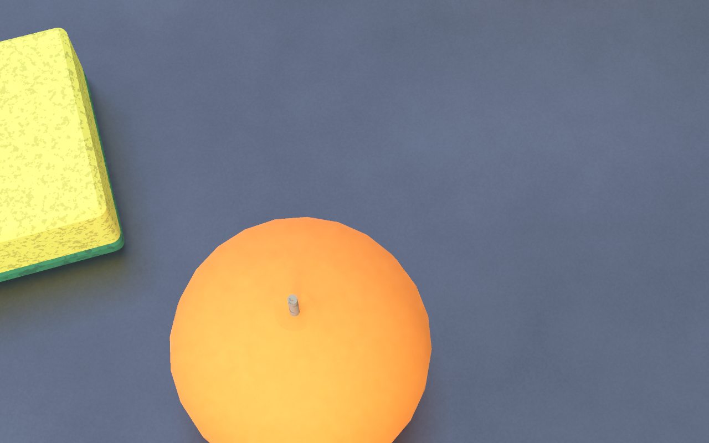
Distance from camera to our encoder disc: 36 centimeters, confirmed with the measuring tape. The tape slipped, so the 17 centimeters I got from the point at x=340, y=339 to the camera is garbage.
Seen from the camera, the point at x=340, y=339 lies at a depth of 30.6 centimeters.
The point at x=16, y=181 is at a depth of 35.8 centimeters.
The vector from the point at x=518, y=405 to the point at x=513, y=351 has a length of 1.7 centimeters.
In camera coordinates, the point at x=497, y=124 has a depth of 39.9 centimeters.
